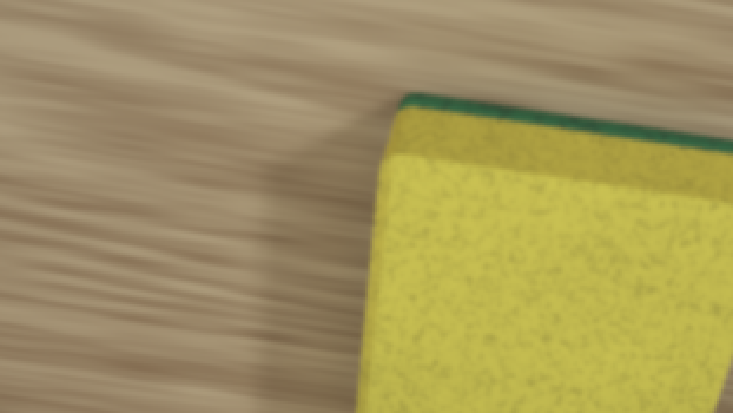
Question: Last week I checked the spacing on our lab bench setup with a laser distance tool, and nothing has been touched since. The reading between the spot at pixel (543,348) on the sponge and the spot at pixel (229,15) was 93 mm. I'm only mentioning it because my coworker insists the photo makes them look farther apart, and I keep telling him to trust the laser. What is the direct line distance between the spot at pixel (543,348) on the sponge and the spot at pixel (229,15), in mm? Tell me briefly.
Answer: It comes to 93 mm.

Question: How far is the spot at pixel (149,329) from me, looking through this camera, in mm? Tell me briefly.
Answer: Depth: 237 mm.

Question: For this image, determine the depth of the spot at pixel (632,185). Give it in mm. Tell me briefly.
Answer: Depth: 165 mm.

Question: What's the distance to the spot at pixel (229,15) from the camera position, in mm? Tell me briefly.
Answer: The depth is 193 mm.

